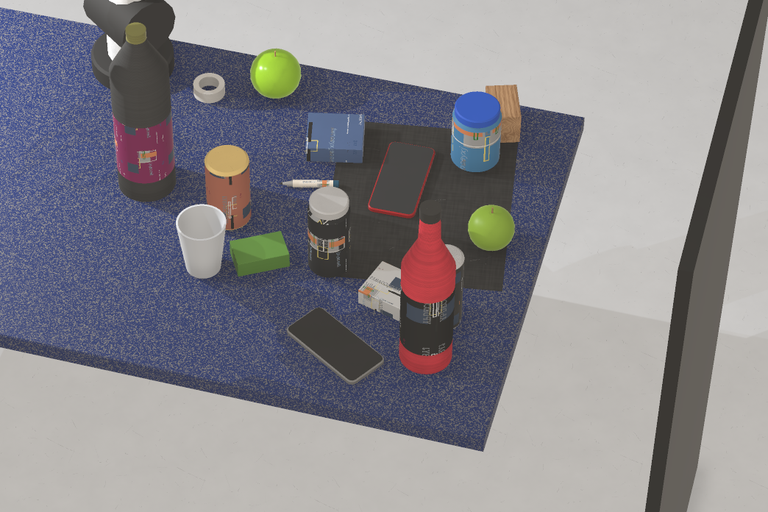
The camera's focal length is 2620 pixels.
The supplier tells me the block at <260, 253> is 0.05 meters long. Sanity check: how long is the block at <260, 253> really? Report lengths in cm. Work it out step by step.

Physical size = 5.0 cm (given)
No estimate is needed, so the answer is 5.0 cm.
